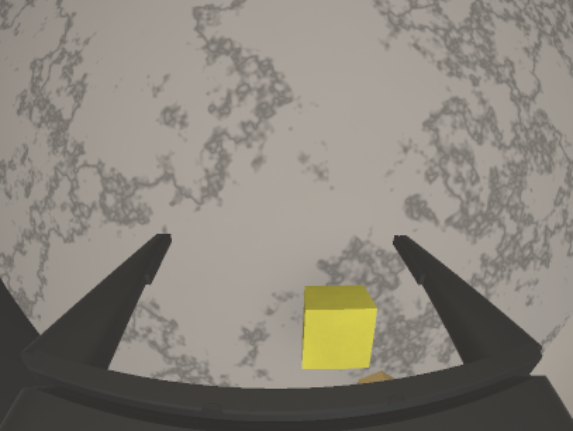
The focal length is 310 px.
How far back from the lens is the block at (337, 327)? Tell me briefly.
That's 16.9 centimetres.
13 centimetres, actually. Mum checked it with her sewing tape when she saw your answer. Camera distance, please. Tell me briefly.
Based on your figure, 13 centimetres.
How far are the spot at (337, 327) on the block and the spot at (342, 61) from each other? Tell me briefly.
I get 13 centimetres.
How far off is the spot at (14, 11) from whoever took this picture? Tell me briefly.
14.7 centimetres.
